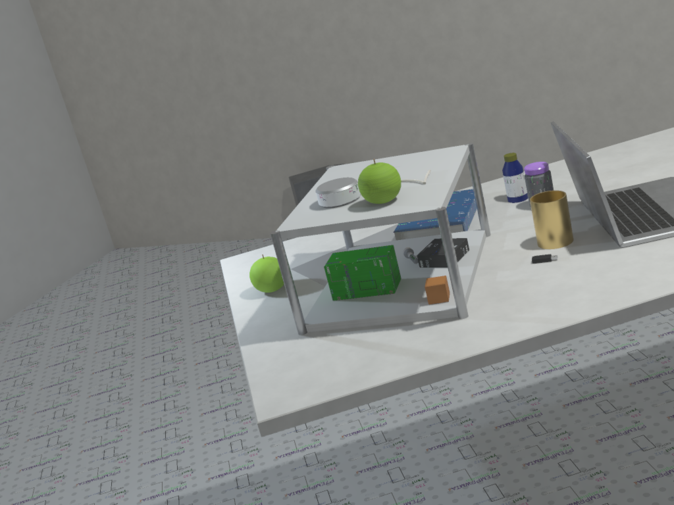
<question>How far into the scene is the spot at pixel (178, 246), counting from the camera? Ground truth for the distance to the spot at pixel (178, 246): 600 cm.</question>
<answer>600 cm</answer>
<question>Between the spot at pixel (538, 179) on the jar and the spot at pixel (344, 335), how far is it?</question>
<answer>Approx. 68 cm</answer>
